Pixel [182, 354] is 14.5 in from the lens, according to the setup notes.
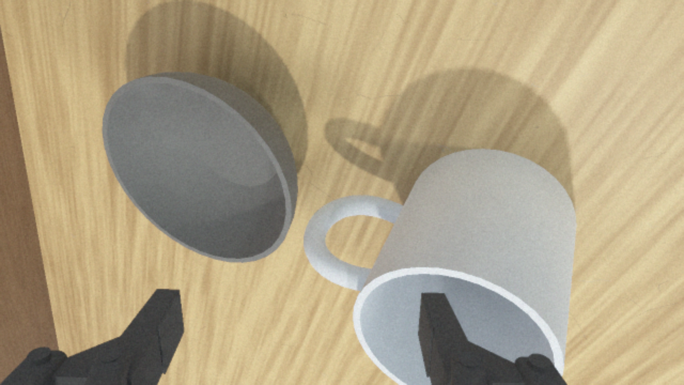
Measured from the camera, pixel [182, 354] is 14.5 in away.
